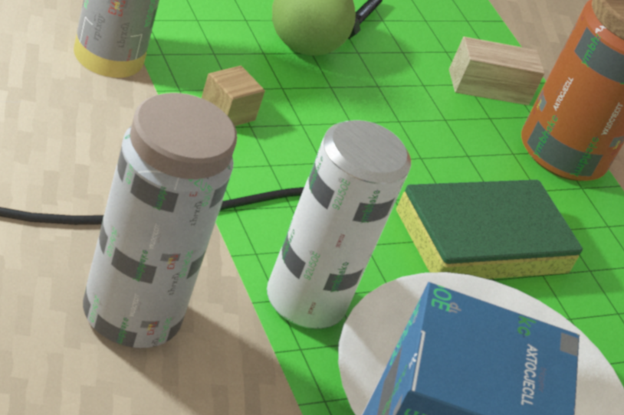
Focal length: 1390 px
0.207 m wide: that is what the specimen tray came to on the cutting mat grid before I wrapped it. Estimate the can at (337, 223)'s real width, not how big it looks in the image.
0.051 m
